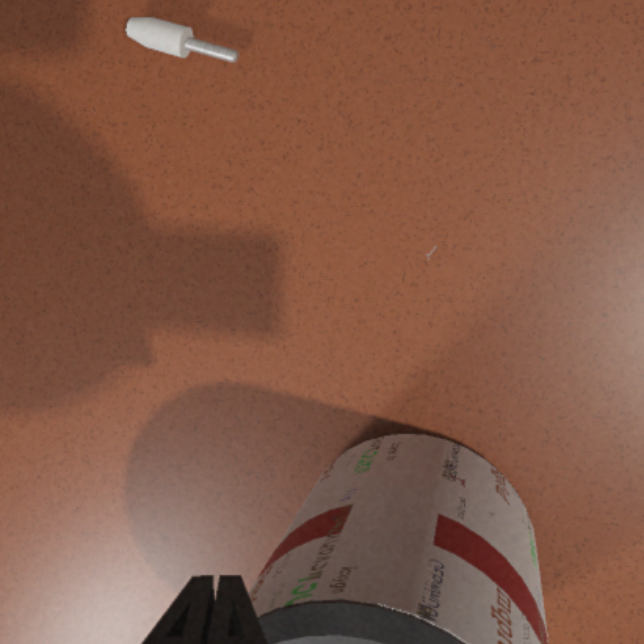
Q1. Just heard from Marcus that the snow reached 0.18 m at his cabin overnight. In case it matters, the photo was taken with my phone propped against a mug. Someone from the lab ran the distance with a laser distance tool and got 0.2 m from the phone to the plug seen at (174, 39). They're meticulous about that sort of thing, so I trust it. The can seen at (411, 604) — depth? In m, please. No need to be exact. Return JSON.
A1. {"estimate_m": 0.12}

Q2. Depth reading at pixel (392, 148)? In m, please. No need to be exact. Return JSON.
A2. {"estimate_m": 0.2}

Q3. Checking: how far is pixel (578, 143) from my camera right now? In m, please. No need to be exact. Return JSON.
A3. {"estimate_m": 0.19}

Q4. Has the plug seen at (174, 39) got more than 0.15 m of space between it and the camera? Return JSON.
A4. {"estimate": true}

